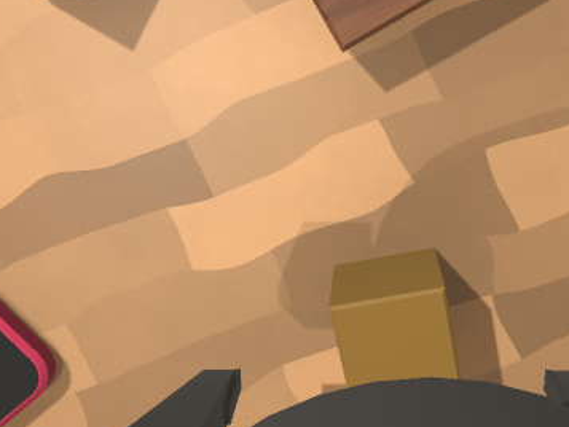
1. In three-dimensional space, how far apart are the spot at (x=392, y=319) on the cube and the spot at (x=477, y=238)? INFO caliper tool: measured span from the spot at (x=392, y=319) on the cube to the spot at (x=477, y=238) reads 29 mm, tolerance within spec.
29 mm.
